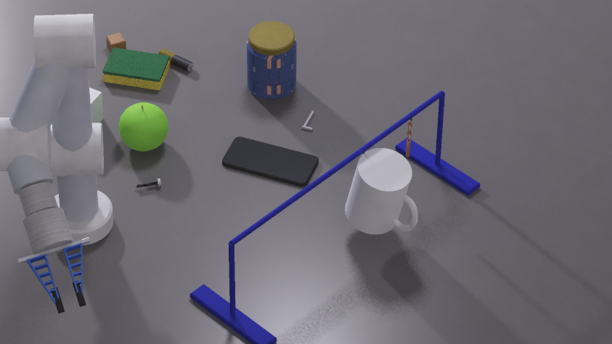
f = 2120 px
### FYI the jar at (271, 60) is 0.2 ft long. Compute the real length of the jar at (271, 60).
0.2 ft

